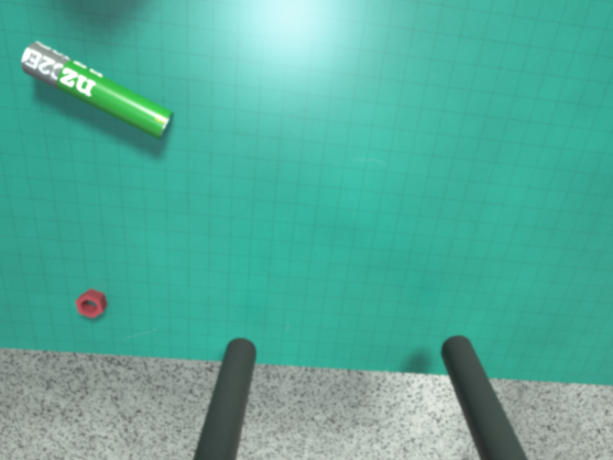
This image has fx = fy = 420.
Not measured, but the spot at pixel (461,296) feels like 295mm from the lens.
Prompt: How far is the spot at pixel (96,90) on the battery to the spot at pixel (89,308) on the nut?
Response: 89mm.

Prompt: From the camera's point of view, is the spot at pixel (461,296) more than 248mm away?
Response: No.

